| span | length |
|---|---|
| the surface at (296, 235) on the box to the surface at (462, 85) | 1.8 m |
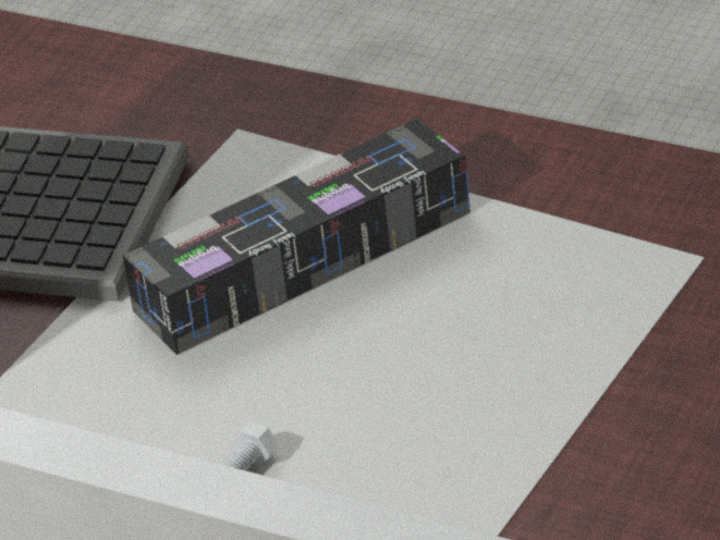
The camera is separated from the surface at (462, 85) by 3.43 m.
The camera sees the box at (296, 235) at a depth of 1.64 m.
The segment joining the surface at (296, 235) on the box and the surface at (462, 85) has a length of 1.8 m.
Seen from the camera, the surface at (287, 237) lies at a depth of 1.64 m.
